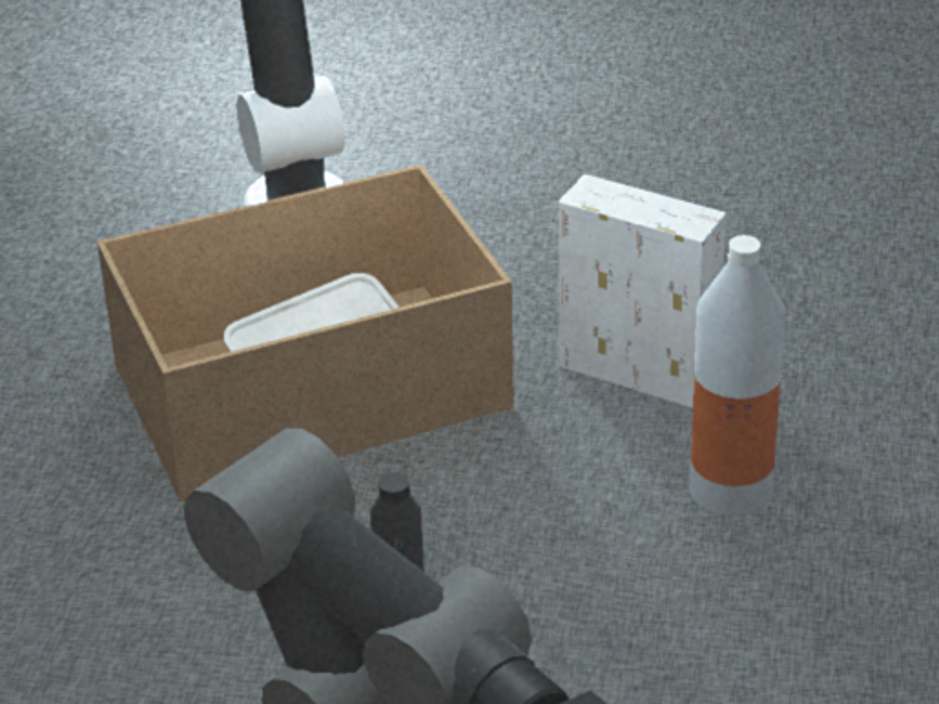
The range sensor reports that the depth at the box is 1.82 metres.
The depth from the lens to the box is 1.82 metres.
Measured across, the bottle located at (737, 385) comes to 0.07 metres.
